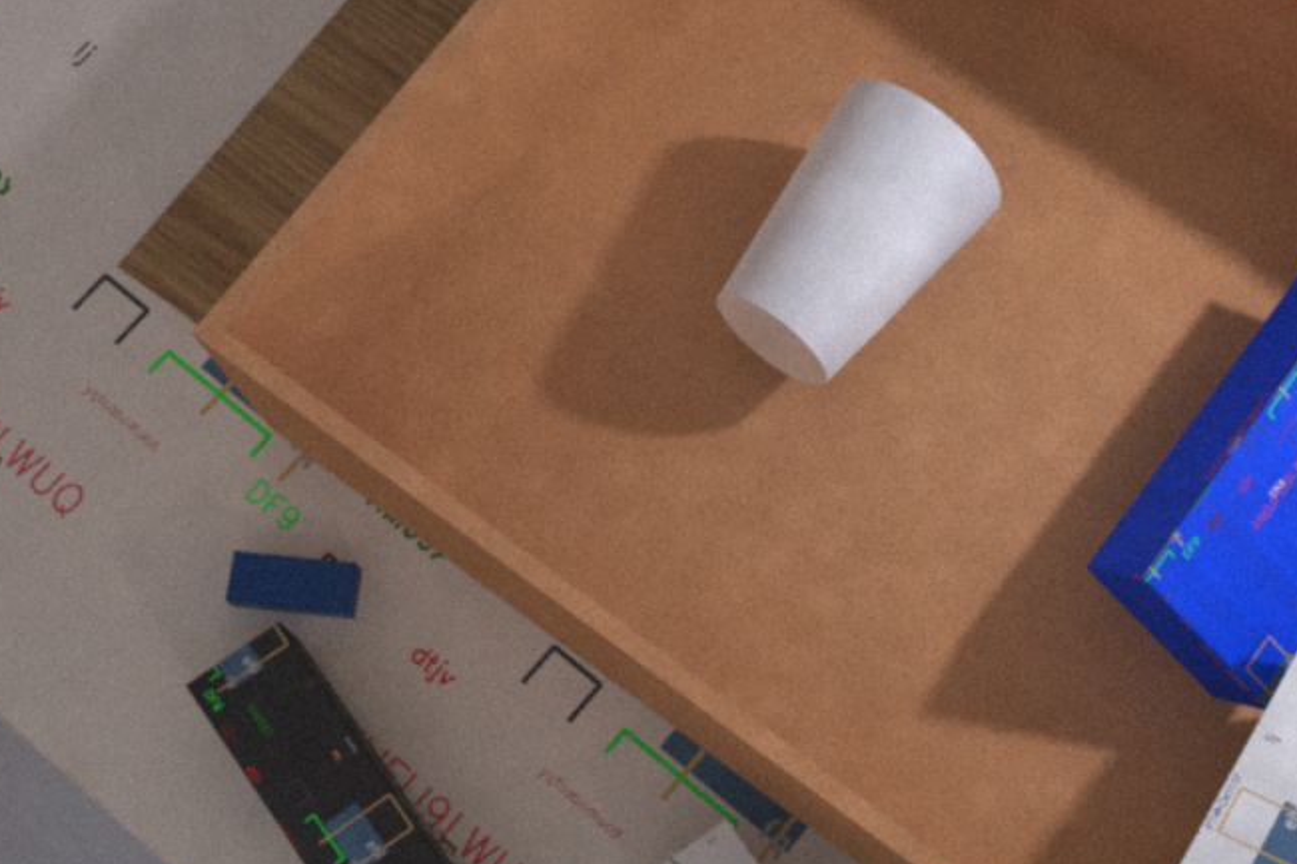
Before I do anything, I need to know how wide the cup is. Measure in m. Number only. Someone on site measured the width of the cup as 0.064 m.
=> 0.064
